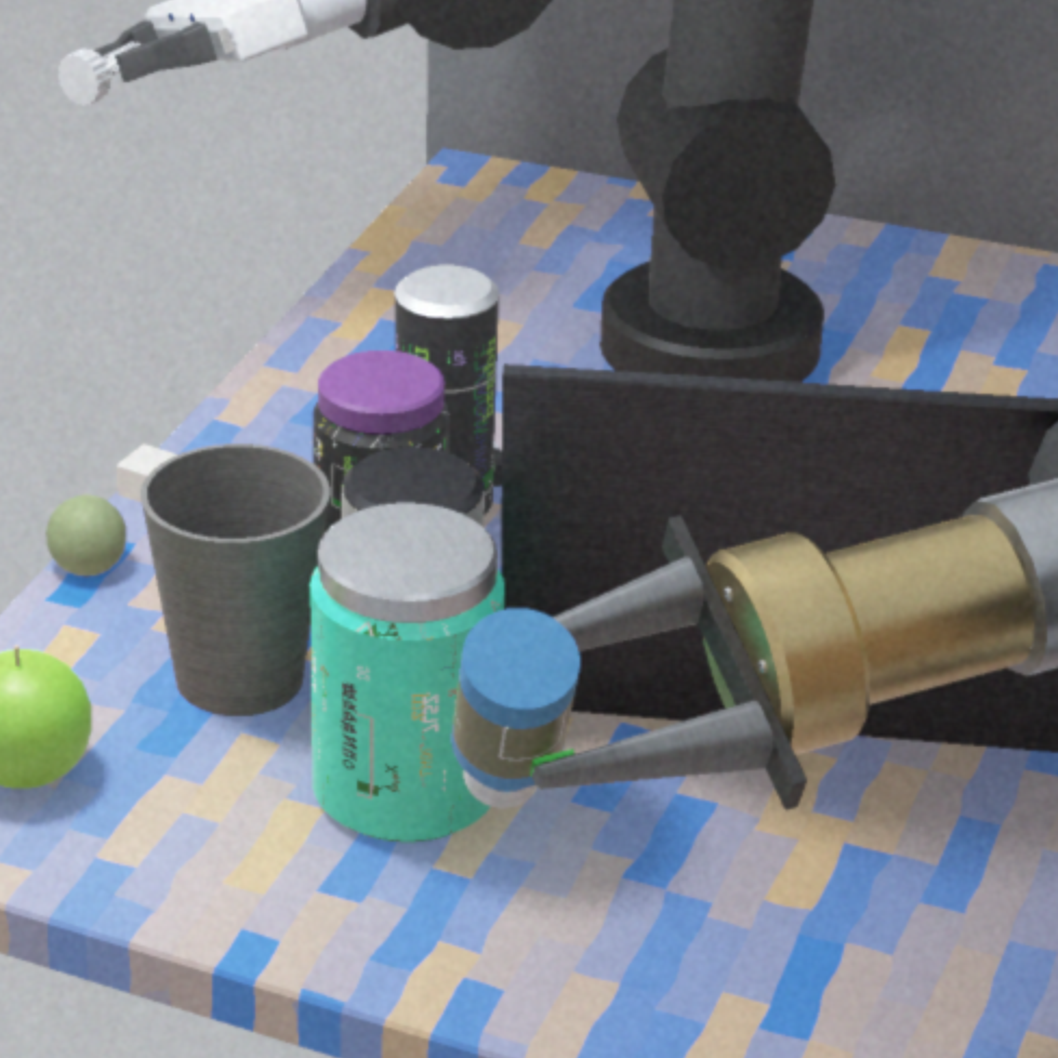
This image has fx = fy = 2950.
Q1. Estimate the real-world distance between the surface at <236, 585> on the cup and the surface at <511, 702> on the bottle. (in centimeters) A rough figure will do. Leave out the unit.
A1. 30

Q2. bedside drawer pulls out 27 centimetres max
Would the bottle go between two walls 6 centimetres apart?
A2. Yep

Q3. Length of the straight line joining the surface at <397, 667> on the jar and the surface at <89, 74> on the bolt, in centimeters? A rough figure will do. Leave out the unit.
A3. 43

